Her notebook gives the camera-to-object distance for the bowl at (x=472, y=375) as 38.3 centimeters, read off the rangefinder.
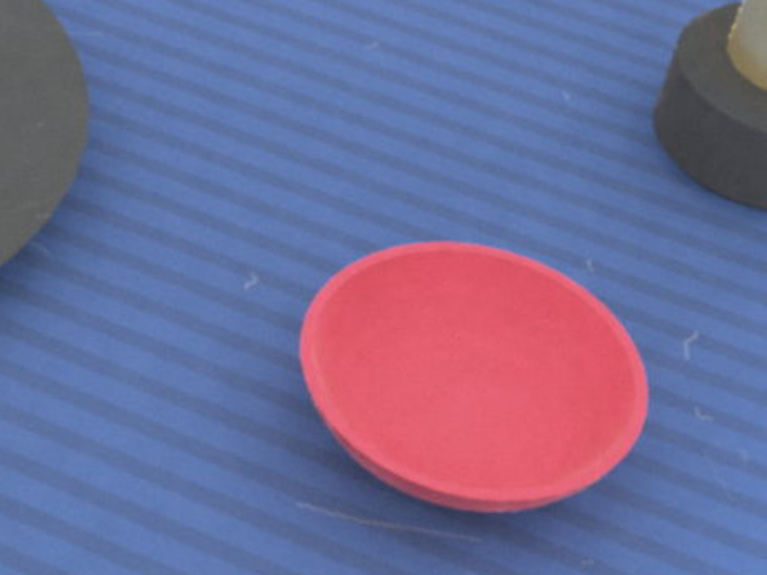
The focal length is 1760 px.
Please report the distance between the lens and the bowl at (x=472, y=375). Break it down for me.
Distance = 38.3 cm, as given
No estimate is needed, so the answer is 38.3 cm.
